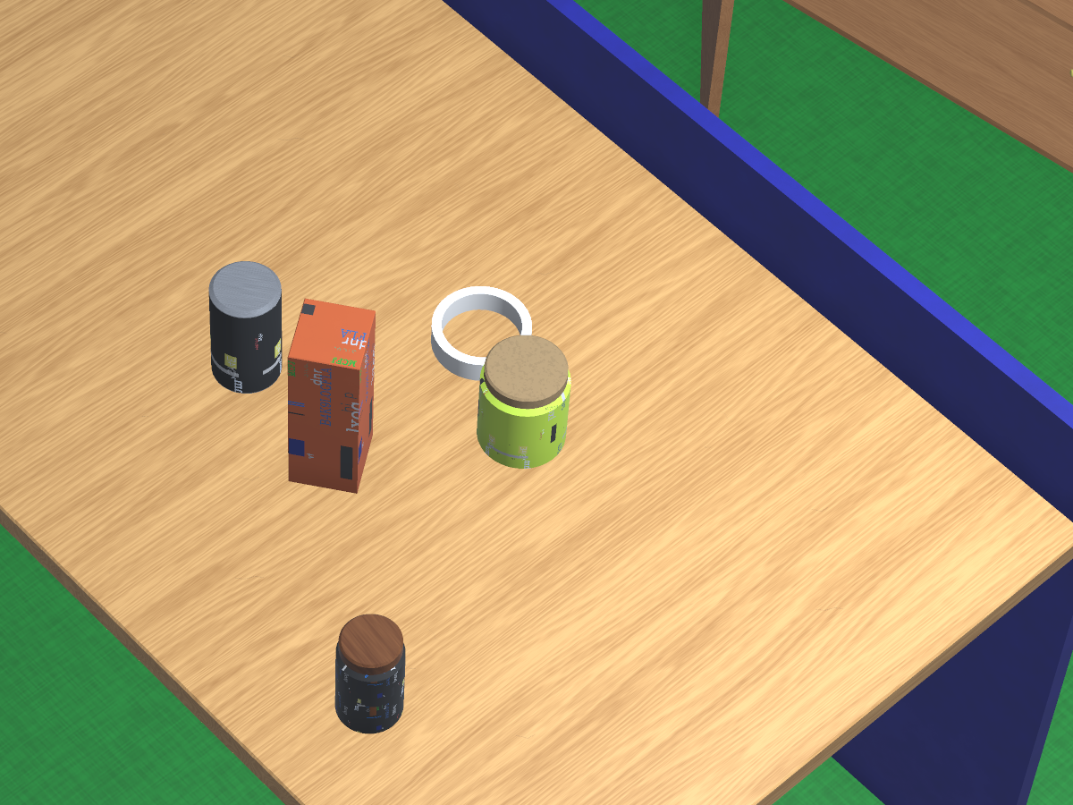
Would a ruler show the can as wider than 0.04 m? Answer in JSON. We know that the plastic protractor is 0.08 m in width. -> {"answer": true}
